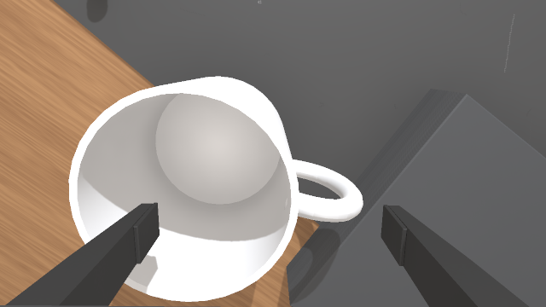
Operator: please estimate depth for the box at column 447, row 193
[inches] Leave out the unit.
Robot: 8
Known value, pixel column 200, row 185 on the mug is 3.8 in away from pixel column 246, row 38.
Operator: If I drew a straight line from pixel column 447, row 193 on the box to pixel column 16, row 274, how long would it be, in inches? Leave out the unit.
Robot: 11.3
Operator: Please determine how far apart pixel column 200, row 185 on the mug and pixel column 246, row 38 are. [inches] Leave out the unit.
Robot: 3.8
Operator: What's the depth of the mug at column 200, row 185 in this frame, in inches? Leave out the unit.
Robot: 9.6
